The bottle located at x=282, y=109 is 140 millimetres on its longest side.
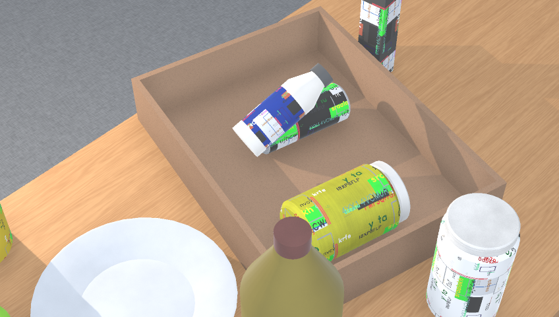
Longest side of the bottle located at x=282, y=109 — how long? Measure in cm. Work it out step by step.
Physical span ≈ 14.0 cm, as given
No estimate is needed, so the answer is 14.0 cm.
